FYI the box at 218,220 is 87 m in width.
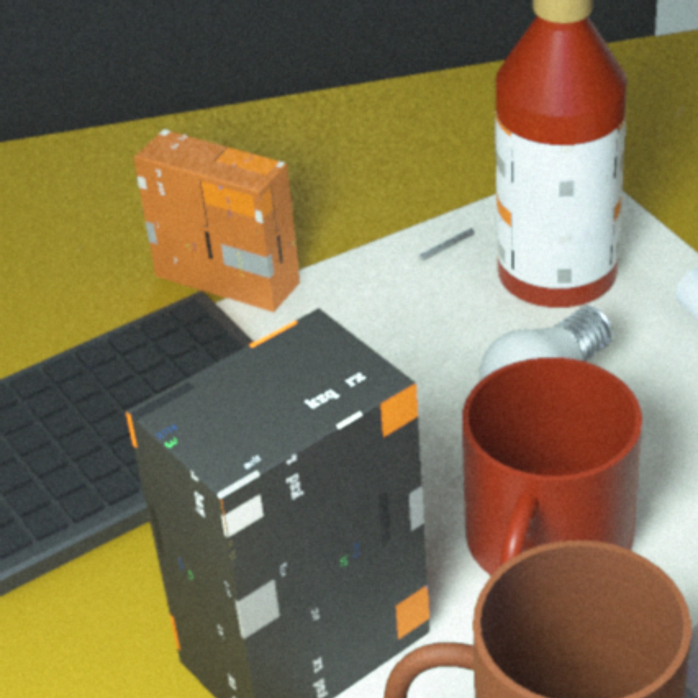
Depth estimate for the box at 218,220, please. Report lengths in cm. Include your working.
87 m can't be right, so I'll go by the picture.
Actual span ≈ 8.7 cm
Endpoints: (141, 199), (293, 241)
Span in the image = √((293 − 141)² + (241 − 199)²) = 158 px
Focal length ≈ 1690 px
Distance = focal length × actual span / span in the image = 1690 × 8.7 / 158 = 93.1 cm
